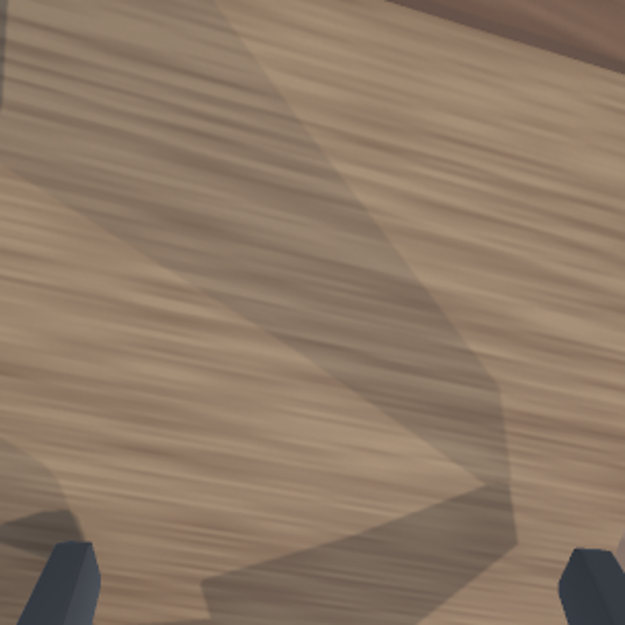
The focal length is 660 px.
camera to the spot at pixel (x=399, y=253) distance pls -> 129 mm.
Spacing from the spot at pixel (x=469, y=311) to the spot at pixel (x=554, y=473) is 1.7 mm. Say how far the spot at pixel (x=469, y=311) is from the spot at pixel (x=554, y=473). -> 1.7 mm can't be right. It looks like about 40 mm.
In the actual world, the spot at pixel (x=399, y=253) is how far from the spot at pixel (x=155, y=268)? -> 46 mm.
